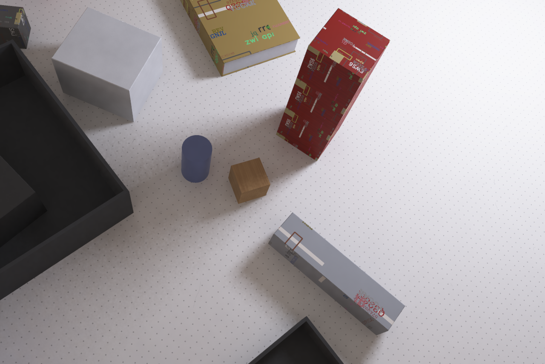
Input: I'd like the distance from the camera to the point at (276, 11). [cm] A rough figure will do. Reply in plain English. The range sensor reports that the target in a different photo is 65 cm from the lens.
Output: It's roughly 83 cm from the lens.
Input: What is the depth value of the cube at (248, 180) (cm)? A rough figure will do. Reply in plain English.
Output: It's roughly 70 cm from the lens.
